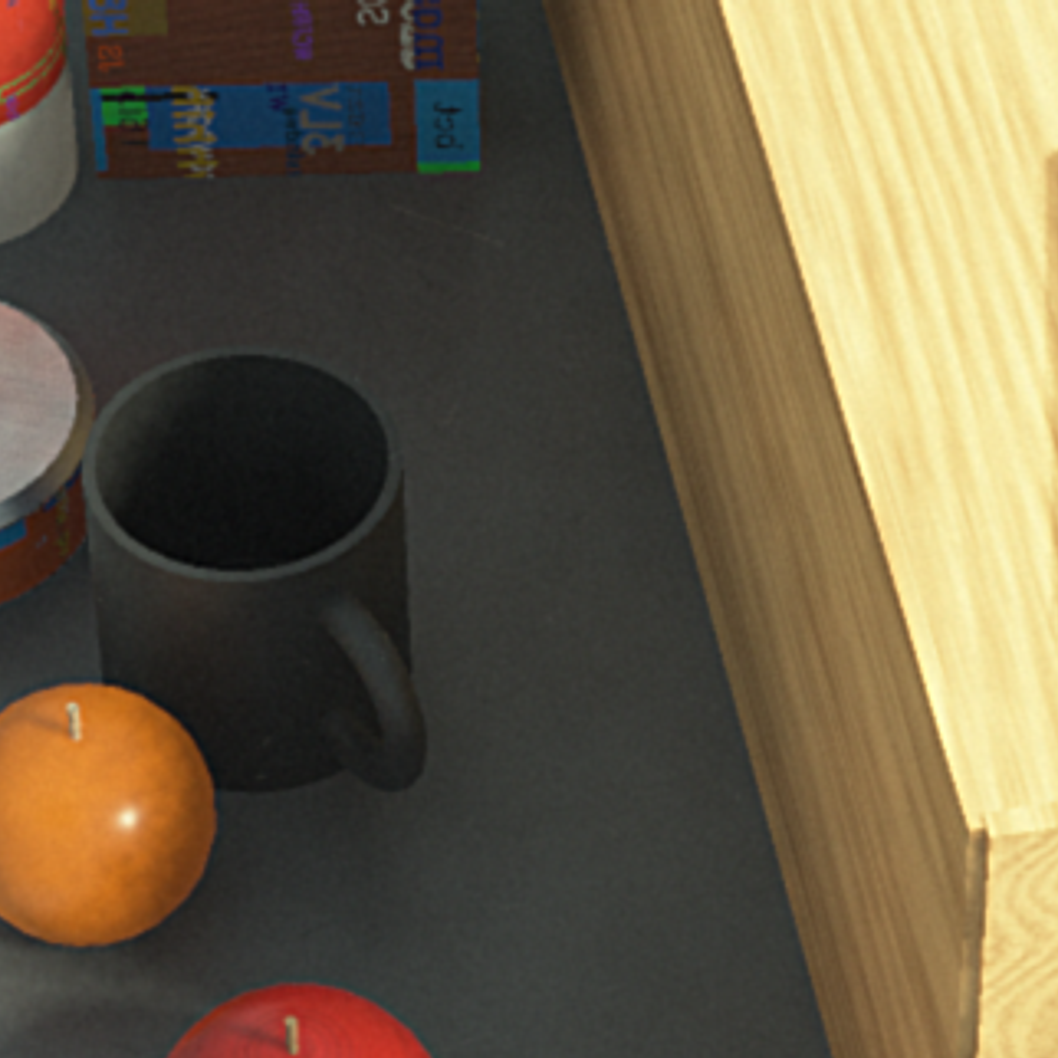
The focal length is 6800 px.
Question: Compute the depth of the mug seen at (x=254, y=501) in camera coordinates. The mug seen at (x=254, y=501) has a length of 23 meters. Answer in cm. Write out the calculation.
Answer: 23 meters can't be right, so I'll go by the picture.
Real size ≈ 10.5 cm
Endpoints: (232, 346), (270, 791)
Size in pixels = √((270 - 232)² + (791 - 346)²) = 447 px
Distance from the camera = focal length · real size / size in pixels = 6800 · 10.5 / 447 = 159.7 cm
